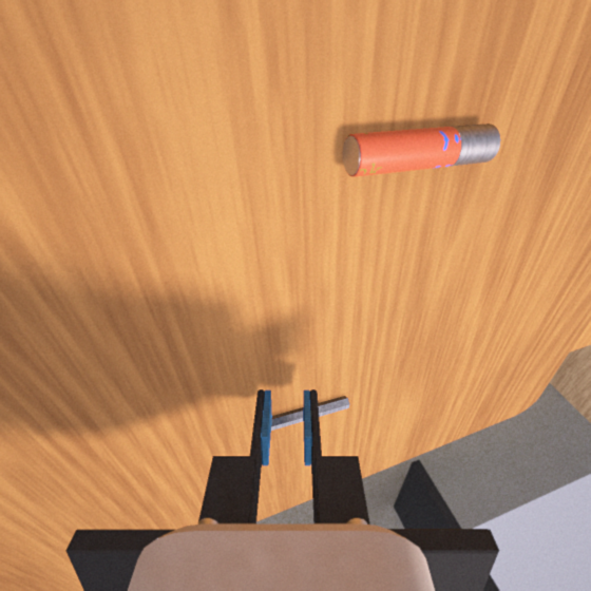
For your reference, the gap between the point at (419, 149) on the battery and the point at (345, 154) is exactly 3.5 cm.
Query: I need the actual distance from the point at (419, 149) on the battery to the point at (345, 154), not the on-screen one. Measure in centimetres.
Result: 3.5 centimetres.
